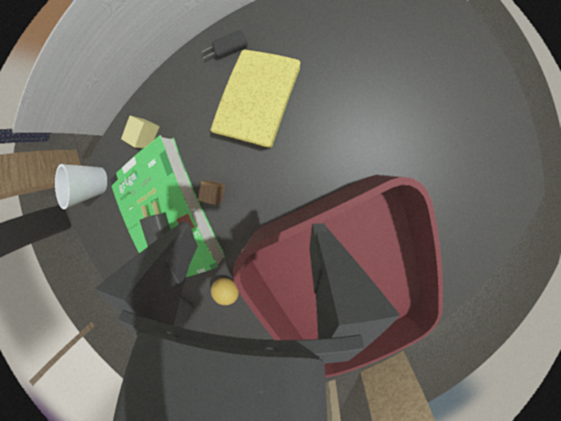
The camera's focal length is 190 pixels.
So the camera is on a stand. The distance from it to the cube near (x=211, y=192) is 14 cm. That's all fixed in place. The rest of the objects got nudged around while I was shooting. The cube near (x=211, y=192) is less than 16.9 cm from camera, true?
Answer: Yes.
